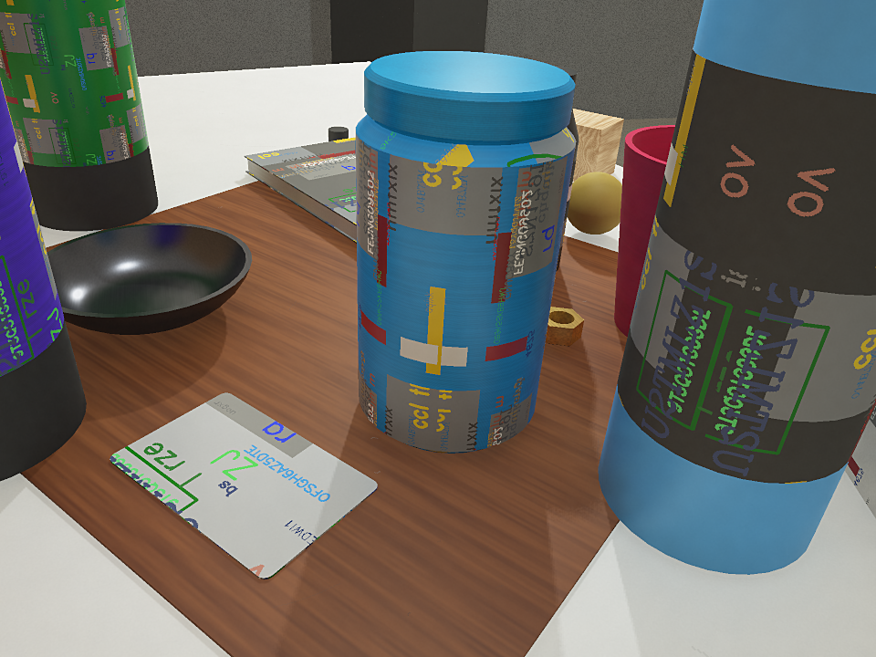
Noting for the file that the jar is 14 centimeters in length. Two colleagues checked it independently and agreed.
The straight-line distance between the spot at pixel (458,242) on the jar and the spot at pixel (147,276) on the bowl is 22 centimeters.
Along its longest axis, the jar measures 14 centimeters.
